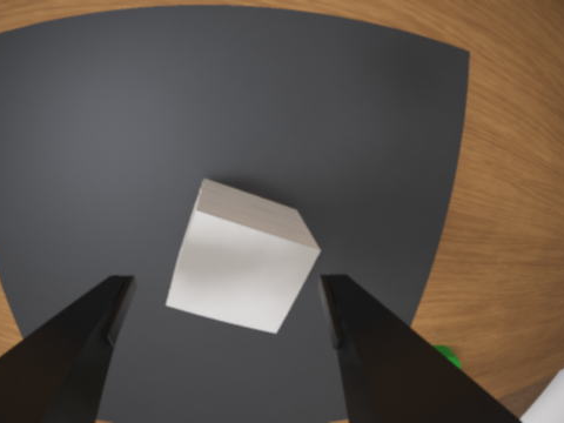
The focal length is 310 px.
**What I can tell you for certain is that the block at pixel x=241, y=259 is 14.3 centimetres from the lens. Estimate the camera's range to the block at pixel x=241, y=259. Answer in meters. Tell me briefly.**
It's 0.143 meters away.

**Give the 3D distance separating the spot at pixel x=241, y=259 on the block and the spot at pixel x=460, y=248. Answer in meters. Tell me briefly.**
It comes to 0.198 meters.

